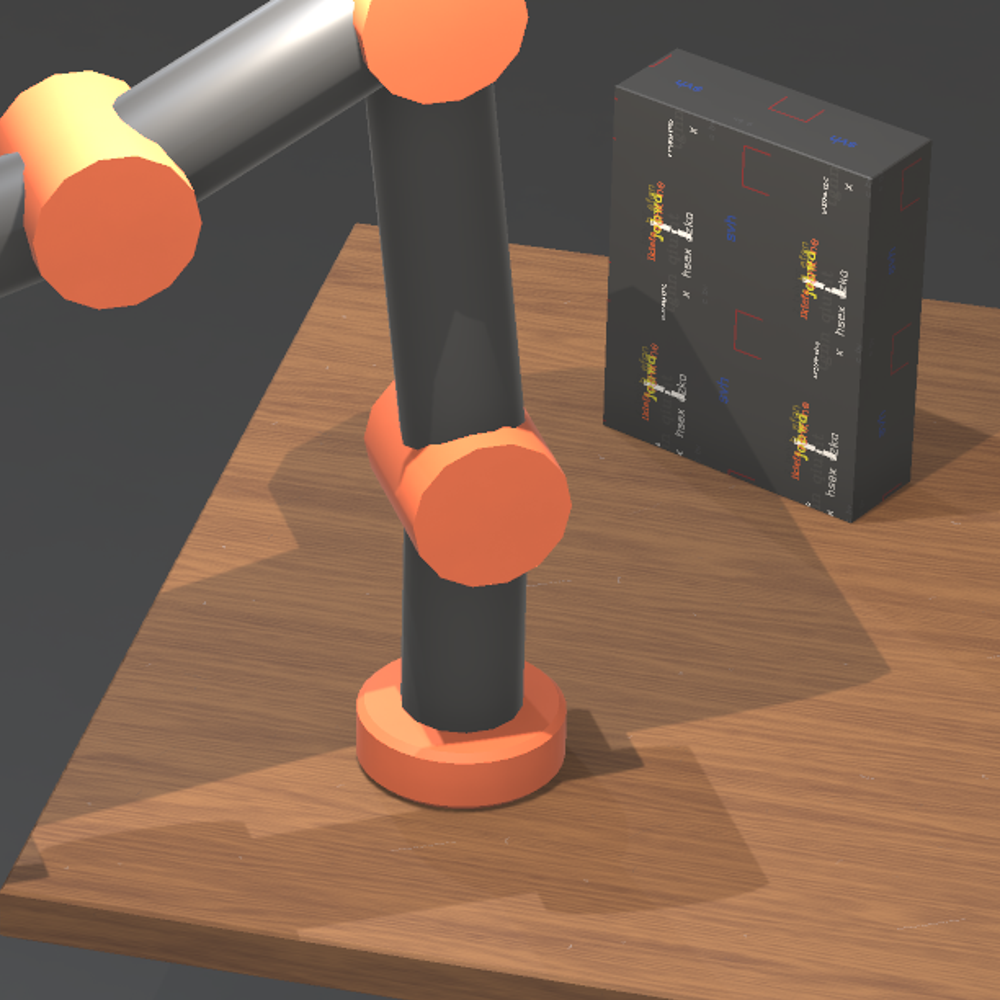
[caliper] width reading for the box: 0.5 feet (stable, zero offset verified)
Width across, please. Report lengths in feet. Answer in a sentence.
I'll go with the given 0.5 feet.
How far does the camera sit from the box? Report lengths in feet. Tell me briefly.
10.3 feet from the camera.
